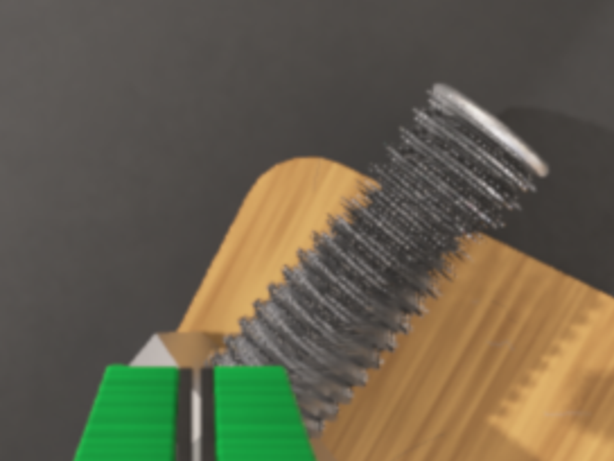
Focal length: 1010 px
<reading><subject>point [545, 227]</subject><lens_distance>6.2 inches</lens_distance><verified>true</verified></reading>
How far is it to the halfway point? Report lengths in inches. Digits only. 3.1
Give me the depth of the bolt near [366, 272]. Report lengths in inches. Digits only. 5.2
